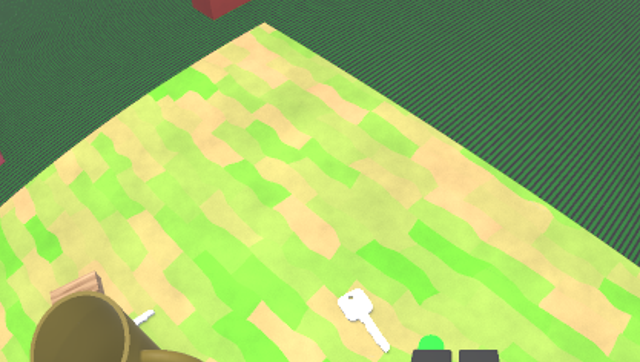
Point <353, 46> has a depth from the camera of 178.9 centimeters.
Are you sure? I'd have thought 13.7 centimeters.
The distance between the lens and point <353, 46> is 178.9 centimeters.
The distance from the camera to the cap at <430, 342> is 33.3 centimeters.
